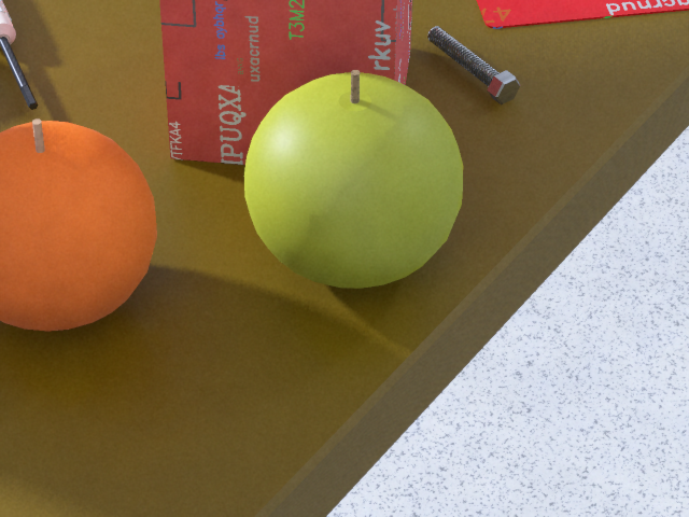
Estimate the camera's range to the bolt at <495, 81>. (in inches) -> 26 inches
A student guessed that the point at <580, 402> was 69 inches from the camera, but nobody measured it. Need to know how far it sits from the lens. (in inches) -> 65 inches
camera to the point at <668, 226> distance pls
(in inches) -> 71 inches
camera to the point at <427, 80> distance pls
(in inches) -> 26 inches
